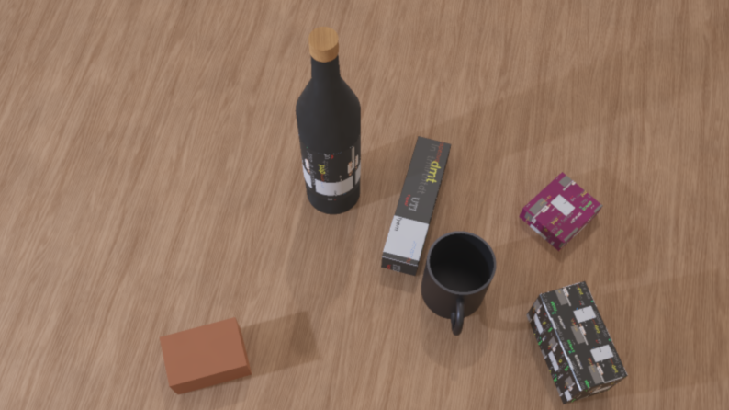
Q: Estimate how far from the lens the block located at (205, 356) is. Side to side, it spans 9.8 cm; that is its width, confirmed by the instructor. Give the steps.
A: Real span = 9.8 cm, as given
Endpoints: (166, 366), (245, 345)
Apparent span = √((245 - 166)² + (366 - 345)²) = 82 px
Focal length ≈ 700 px
Depth = focal length · real span / apparent span = 700 · 9.8 / 82 = 83.7 cm
